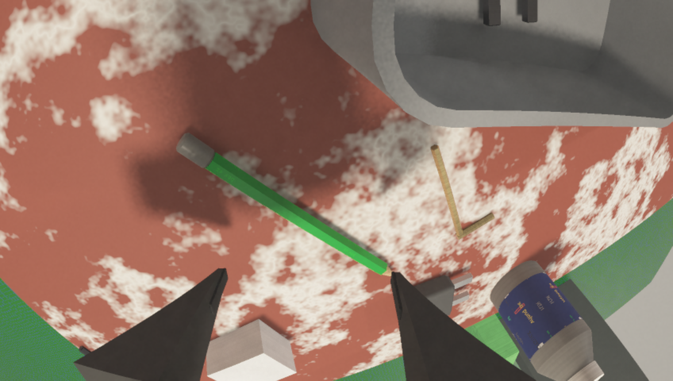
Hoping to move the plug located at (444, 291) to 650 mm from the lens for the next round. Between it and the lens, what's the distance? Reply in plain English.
The range from the camera to the plug located at (444, 291) is 214 mm.

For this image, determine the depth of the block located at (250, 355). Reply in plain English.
Along the camera's viewing axis, the block located at (250, 355) is 186 mm out.

